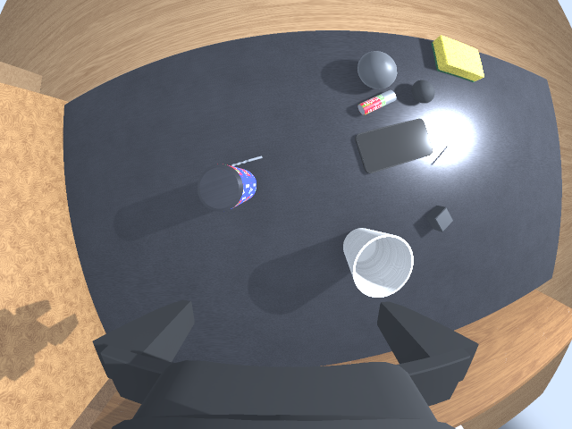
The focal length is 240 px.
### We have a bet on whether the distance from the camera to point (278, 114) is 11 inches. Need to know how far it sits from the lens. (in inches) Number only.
14.4

